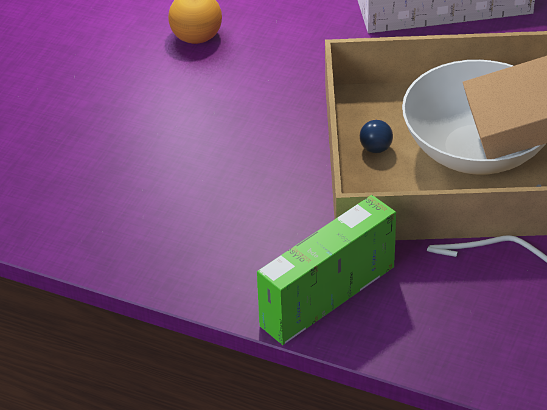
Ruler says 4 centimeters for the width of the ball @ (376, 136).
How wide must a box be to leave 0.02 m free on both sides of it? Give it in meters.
0.08 m.
